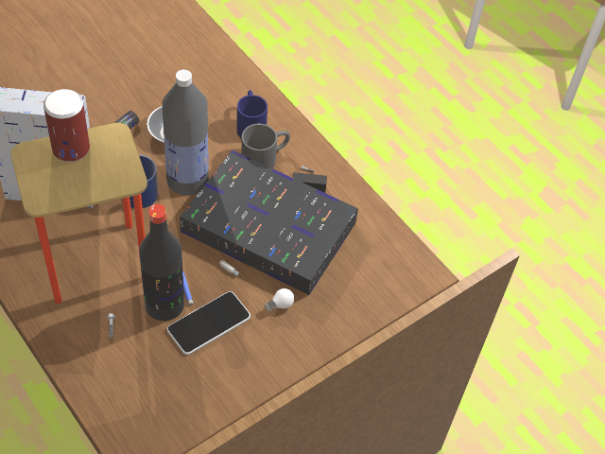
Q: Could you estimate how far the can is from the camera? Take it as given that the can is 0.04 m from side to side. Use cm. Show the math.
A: Real span ≈ 4.0 cm (as stated)
Edge pixels: (49, 128), (85, 122)
Span in pixels = sqrt((85 - 49)^2 + (128 - 122)^2) = 36 px
Focal length ≈ 1060 px
Distance from the camera = focal length * real span / span in pixels = 1060 * 4.0 / 36 = 117.8 cm
